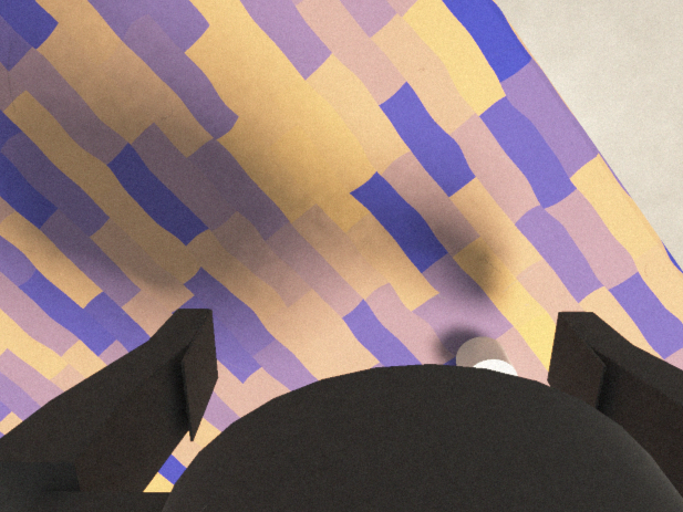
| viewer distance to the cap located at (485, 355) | 156 mm |
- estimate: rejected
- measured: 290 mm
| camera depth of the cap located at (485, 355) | 290 mm |
